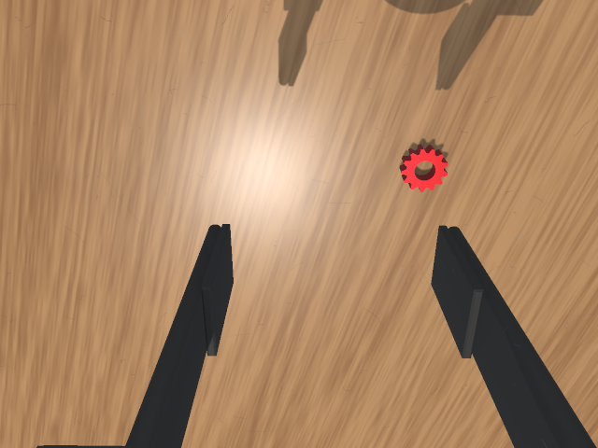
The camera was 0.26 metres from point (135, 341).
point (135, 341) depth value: 0.26 metres
